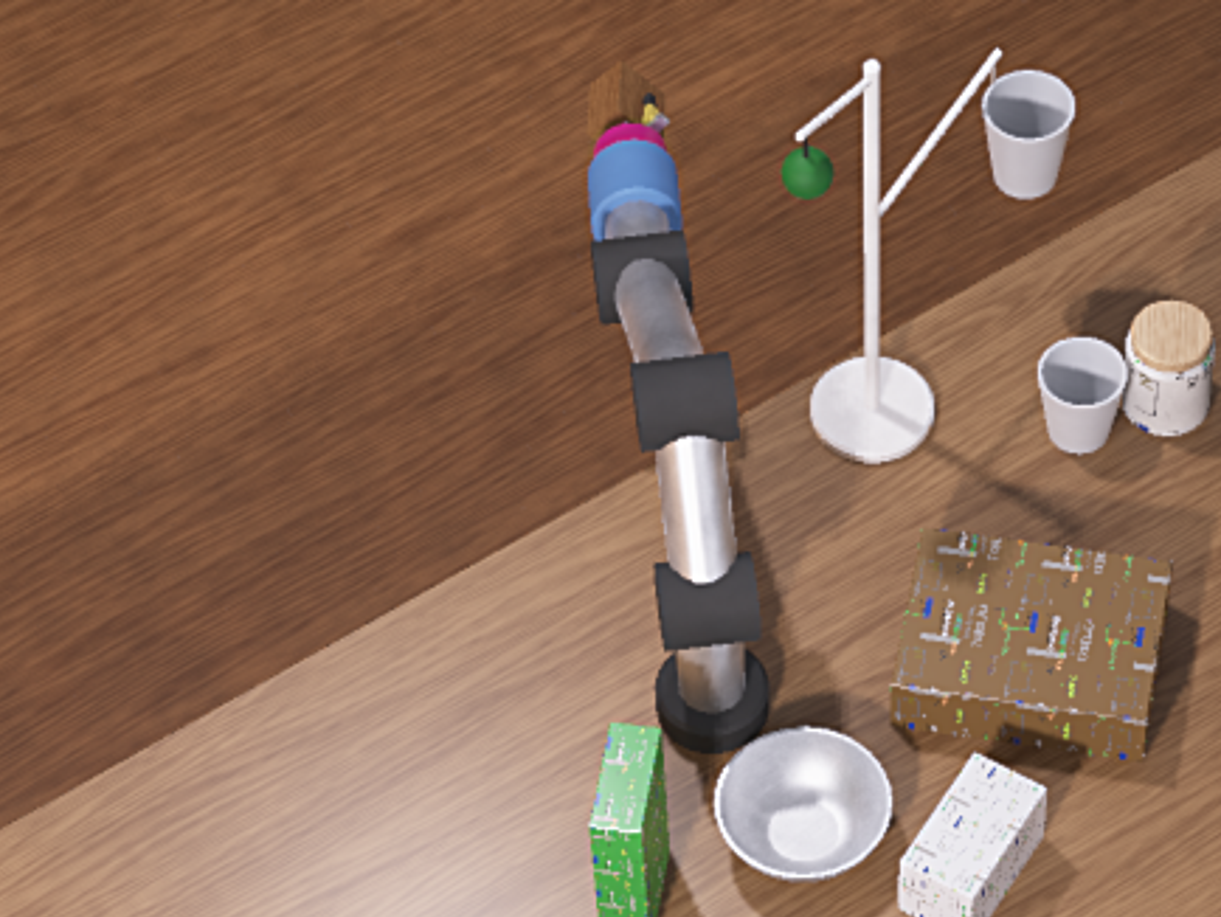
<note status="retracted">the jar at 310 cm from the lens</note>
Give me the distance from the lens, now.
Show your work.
Real span ≈ 11.2 cm
Edges: (1165, 435), (1173, 303)
Span in pixels = sqrt((1173 - 1165)^2 + (435 - 303)^2) = 132 px
Focal length ≈ 4660 px
Depth = focal length * real span / span in pixels = 4660 * 11.2 / 132 = 395.4 cm
